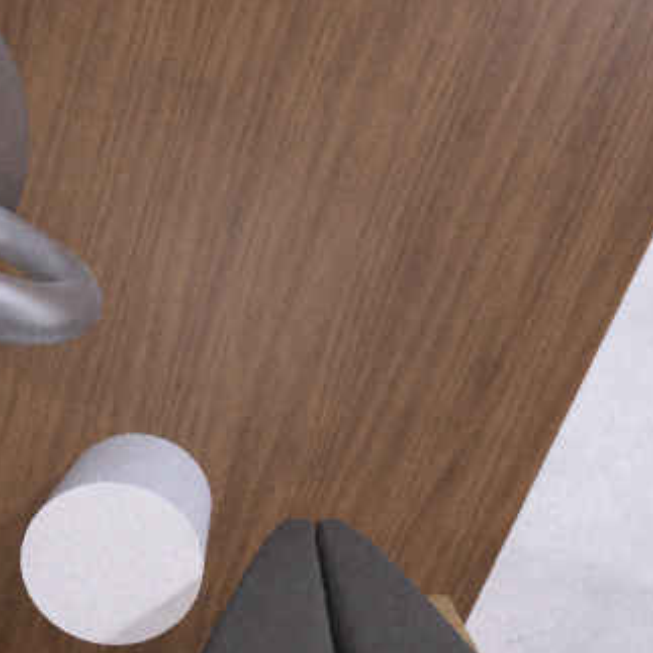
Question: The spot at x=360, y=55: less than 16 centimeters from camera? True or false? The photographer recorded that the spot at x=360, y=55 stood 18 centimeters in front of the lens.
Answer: False.

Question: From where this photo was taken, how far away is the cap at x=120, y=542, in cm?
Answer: 15.3

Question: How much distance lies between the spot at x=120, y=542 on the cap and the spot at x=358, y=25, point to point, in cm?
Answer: 16.2

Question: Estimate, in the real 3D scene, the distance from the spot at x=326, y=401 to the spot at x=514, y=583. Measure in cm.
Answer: 10

